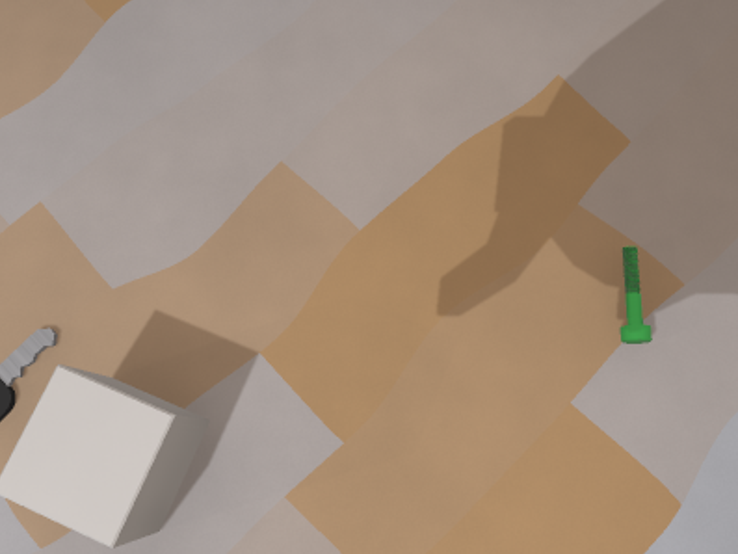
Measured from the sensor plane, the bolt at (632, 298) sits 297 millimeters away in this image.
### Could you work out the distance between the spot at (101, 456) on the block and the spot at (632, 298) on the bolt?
234 millimeters

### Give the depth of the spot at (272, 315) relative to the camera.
310 millimeters

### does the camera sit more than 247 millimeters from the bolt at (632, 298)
yes

